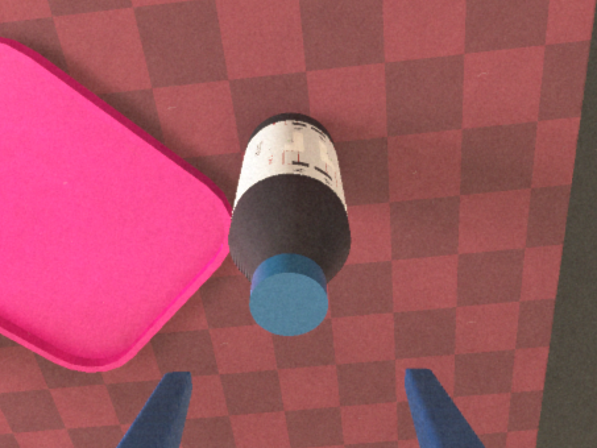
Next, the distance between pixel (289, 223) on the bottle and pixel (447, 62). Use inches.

Estimated: 6.1 inches.

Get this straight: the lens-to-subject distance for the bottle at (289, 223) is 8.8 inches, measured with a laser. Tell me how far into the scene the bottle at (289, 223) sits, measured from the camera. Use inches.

Using the given value, 8.8 inches.

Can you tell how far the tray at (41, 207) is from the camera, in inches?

13.8 inches from the camera.

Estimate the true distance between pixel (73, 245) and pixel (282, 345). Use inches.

It comes to 6.6 inches.

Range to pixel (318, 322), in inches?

The depth is 8.4 inches.

